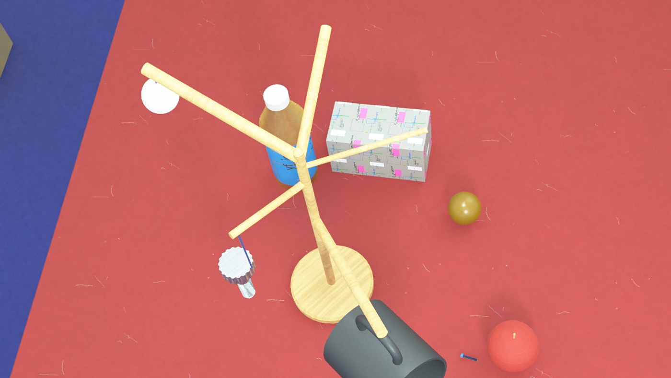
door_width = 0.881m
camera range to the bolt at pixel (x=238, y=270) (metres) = 1.071
